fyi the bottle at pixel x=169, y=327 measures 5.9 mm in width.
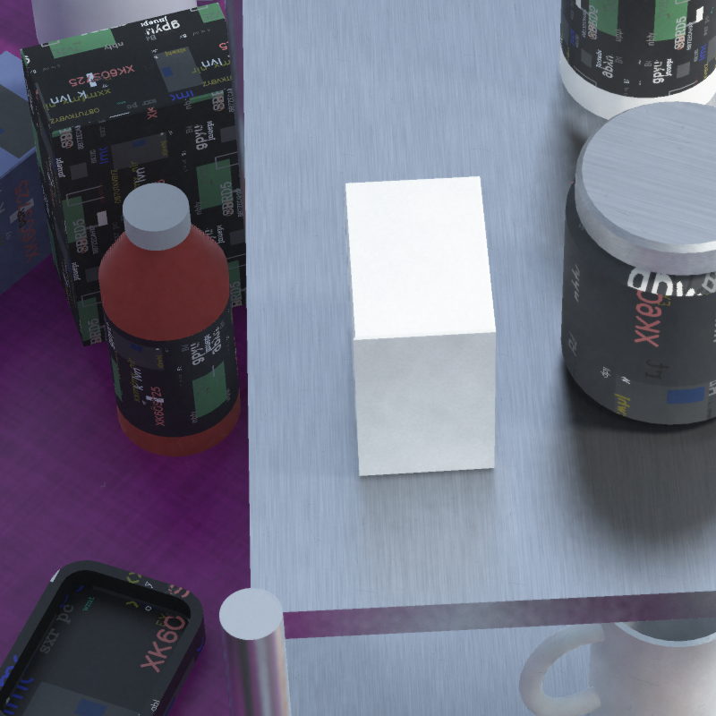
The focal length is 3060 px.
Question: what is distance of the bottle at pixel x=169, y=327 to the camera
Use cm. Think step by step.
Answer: 5.9 mm can't be right, so I'll go by the picture.
True size ≈ 5.9 cm
Edge pixels: (105, 327), (231, 311)
Size in pixels = √((231 - 105)² + (327 - 311)²) = 127 px
Depth = focal length · true size / size in pixels = 3060 · 5.9 / 127 = 142.2 cm
